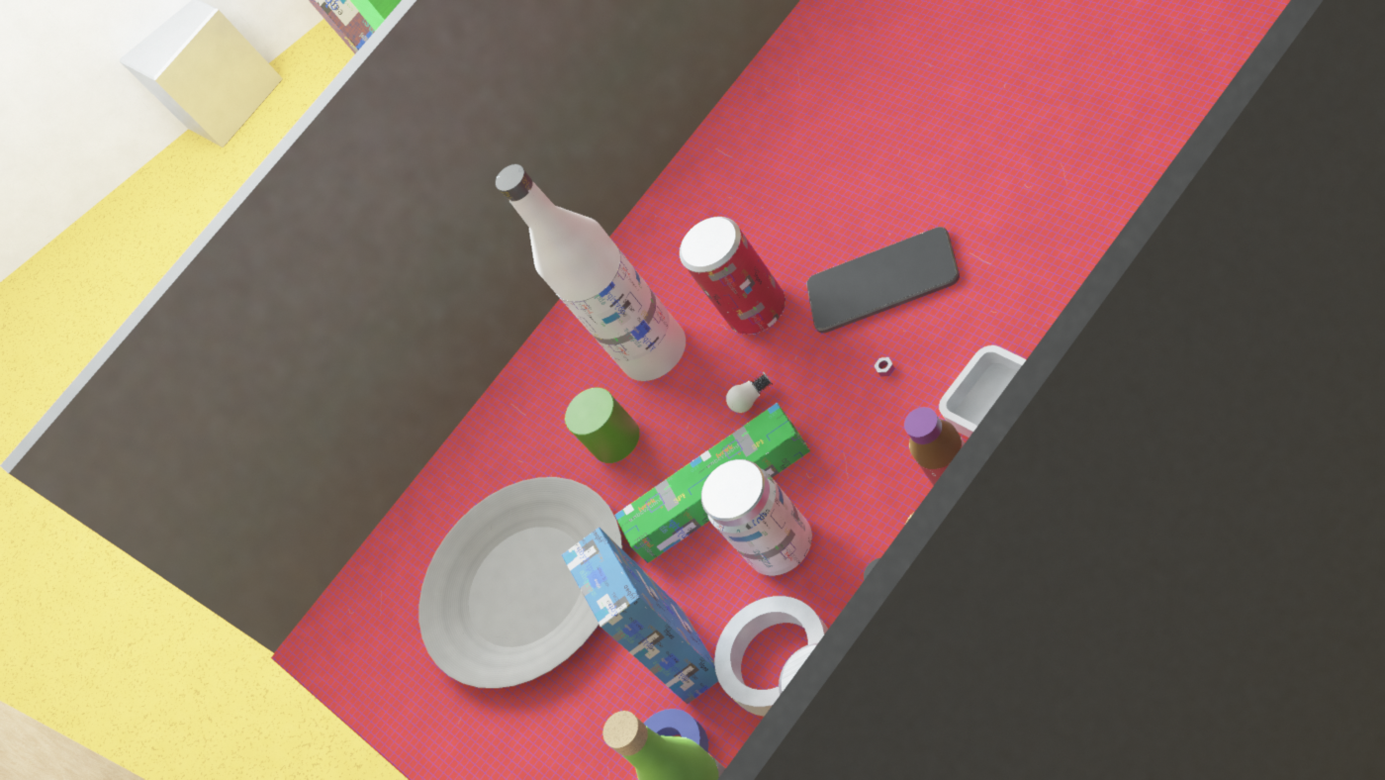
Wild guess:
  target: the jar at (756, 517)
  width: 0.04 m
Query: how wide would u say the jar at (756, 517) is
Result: 0.07 m
